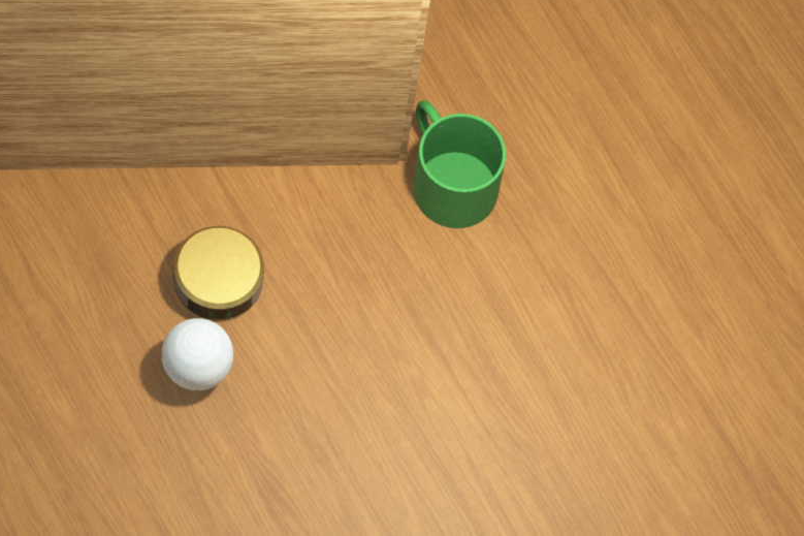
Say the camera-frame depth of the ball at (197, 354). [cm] Looks like 361cm.
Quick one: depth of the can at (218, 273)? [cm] The can at (218, 273) sits about 368cm away.
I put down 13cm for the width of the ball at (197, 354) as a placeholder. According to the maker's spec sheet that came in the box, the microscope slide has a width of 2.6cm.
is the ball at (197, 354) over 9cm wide nope
